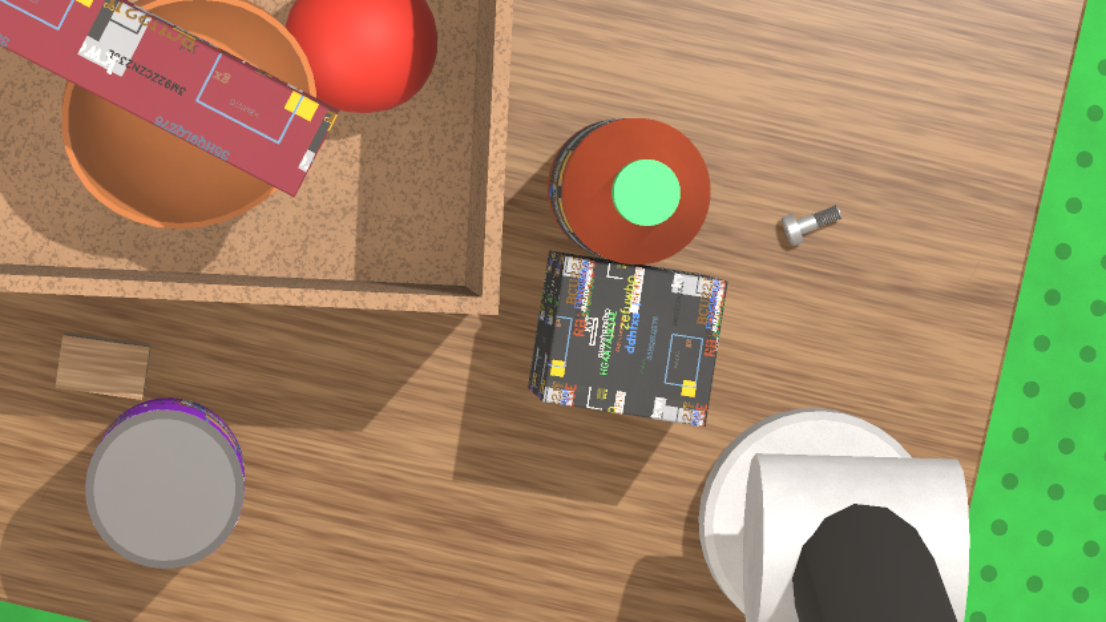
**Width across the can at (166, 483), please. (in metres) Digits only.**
0.07

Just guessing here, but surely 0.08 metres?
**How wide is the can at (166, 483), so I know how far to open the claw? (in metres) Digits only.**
0.07

